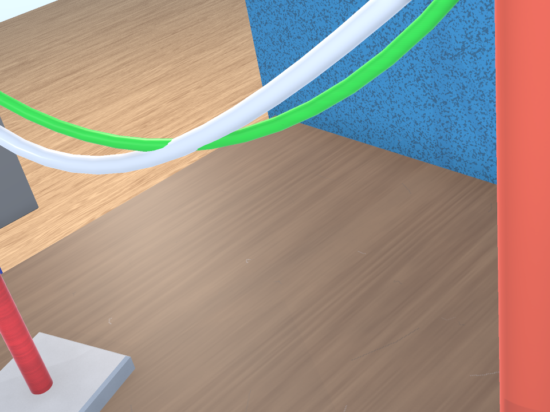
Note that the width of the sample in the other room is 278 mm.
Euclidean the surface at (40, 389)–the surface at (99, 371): 38 mm
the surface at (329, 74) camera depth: 678 mm
